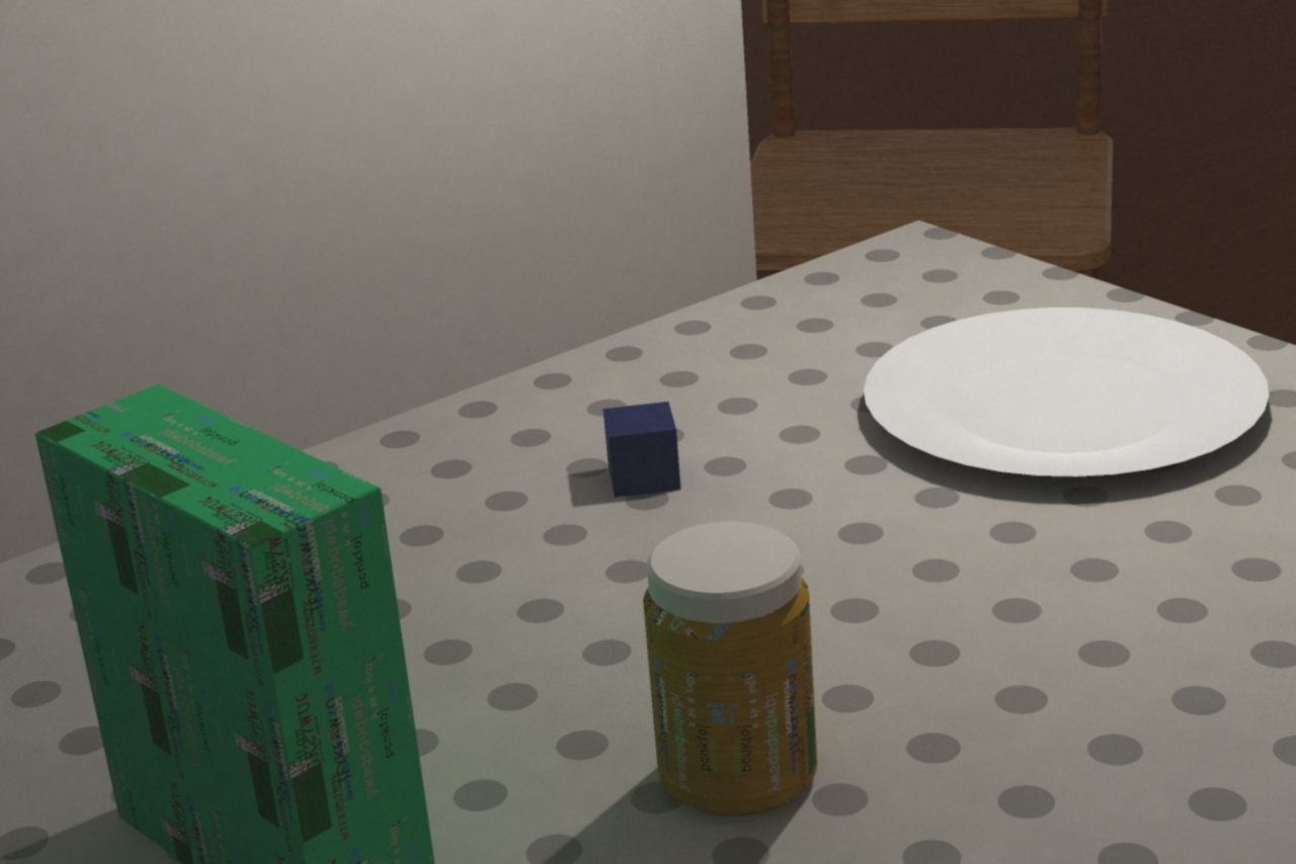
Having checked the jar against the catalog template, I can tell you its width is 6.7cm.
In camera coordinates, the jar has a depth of 87.9cm.
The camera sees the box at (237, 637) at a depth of 80.1cm.
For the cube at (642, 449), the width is 3.8cm.
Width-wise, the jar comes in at 6.7cm.
